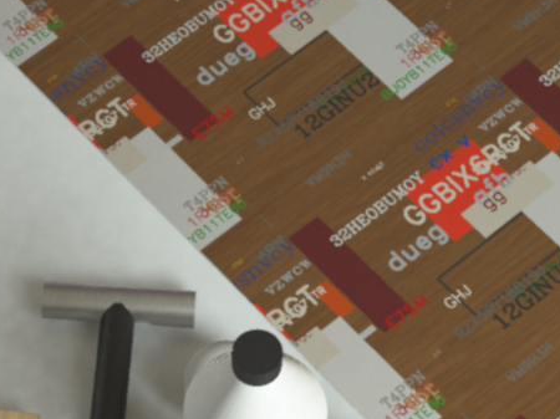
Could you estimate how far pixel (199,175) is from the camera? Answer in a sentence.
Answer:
Its depth is about 277 cm.
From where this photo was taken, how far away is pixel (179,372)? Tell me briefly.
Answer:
182 cm or so.
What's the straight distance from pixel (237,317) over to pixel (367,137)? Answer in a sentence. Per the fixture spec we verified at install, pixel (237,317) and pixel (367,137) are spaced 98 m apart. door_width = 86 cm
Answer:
I think there's been a mix-up: it looks like 98 cm, not 98 m.
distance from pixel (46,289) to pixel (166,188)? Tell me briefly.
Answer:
Estimated: 95 cm.
